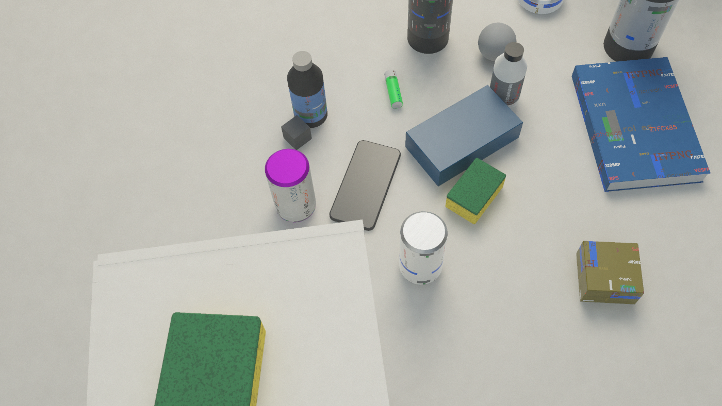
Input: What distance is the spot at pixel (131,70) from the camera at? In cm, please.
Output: 131.9 centimeters.
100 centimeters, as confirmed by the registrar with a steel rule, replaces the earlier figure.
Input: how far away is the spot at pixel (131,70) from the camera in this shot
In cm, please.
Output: 100 centimeters.
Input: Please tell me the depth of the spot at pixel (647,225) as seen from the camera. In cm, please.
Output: 86.3 centimeters.
